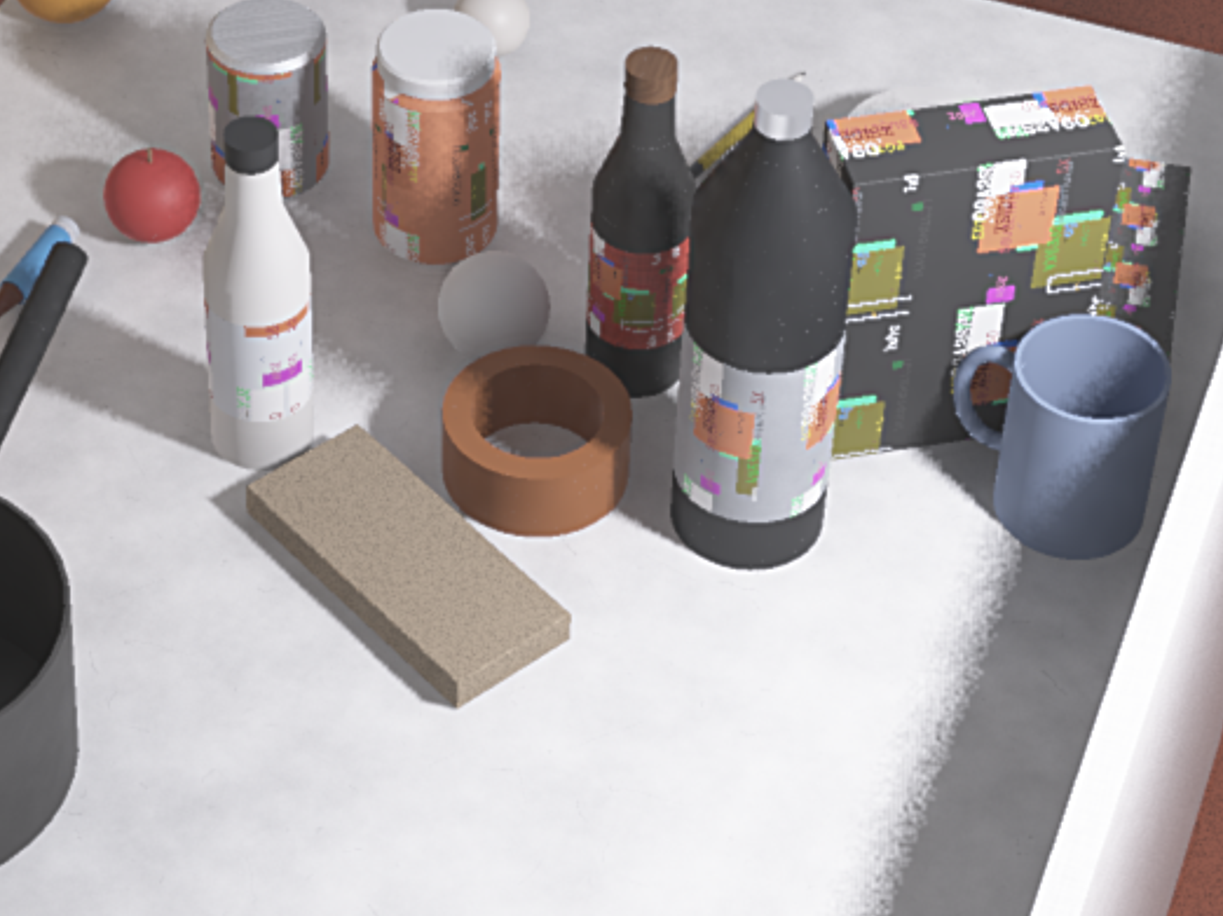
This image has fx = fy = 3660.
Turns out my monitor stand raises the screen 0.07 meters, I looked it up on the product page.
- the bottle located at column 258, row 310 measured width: 0.06 meters
